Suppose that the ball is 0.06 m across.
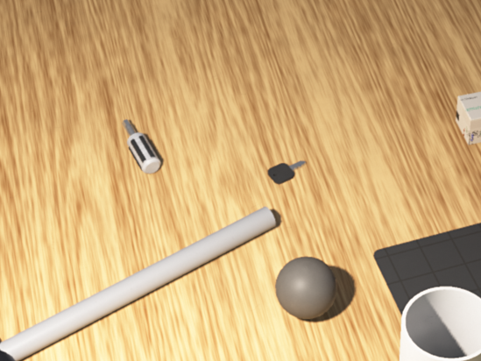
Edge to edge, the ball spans 0.06 m.
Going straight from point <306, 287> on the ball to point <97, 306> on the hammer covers 0.21 m.
